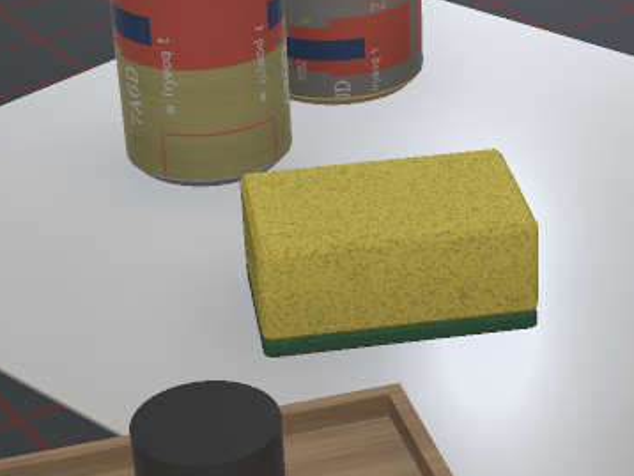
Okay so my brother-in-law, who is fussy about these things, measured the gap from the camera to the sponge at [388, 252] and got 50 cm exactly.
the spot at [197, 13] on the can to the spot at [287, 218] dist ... 9.3 cm.
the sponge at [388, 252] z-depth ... 50 cm.
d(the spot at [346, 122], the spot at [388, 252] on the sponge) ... 15 cm.
